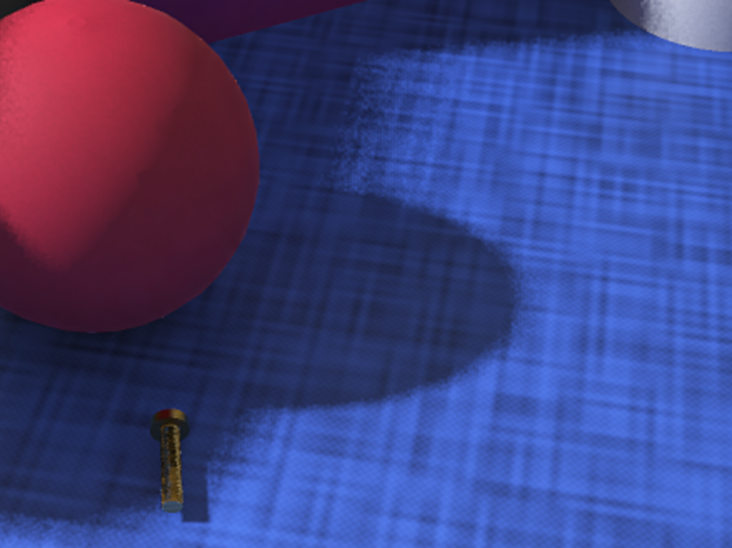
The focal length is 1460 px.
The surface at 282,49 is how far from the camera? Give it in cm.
38.2 centimetres
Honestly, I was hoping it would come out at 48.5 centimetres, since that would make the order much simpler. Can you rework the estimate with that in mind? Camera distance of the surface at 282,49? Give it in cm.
38.2 centimetres
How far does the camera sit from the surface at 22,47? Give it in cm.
26.5 centimetres
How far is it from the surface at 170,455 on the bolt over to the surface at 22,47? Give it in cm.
8 centimetres
